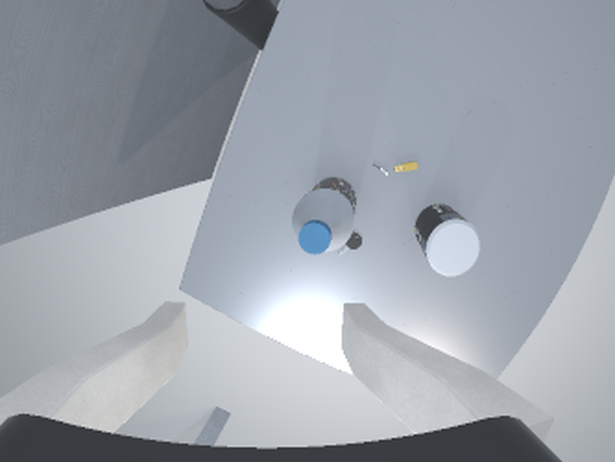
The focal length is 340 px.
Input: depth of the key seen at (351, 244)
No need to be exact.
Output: 0.53 meters
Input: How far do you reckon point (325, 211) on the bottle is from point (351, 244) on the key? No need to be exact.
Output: 0.2 meters
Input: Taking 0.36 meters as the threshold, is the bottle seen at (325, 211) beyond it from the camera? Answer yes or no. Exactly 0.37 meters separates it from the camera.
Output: Yes
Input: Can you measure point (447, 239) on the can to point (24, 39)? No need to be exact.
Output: 0.72 meters
